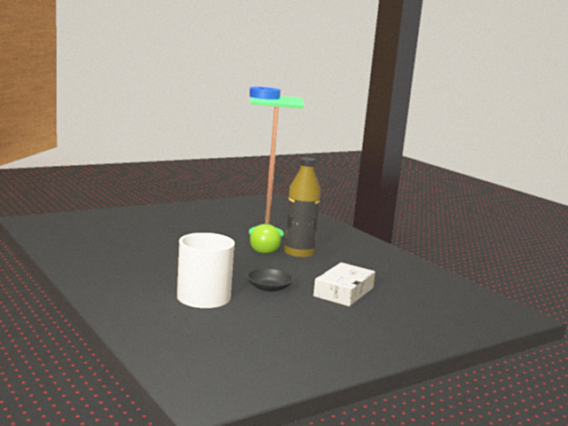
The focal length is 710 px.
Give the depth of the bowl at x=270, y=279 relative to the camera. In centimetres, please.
About 130.6 centimetres.
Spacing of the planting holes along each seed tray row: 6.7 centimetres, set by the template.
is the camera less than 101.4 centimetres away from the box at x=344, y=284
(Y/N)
N
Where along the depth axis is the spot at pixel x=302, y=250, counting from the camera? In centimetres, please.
Somewhere near 145.1 centimetres.
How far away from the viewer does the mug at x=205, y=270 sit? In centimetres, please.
Its depth is about 115.4 centimetres.
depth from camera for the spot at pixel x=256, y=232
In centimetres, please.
Roughly 143.2 centimetres.
